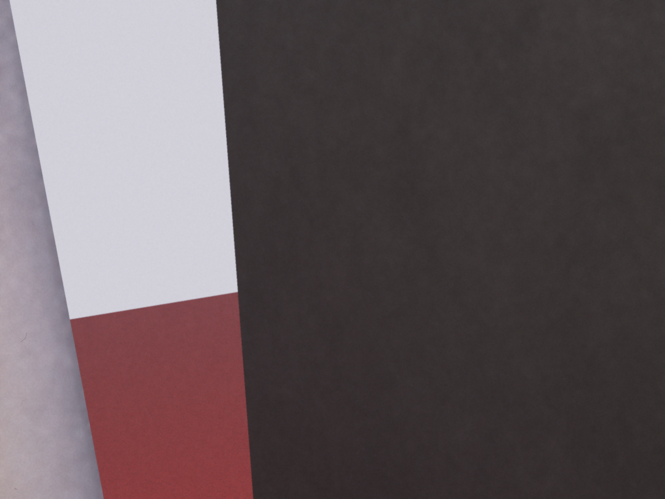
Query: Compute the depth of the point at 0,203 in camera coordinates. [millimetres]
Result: 476
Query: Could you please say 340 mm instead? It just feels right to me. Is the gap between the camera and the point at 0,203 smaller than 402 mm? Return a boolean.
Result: False
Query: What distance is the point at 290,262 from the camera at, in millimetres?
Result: 1000
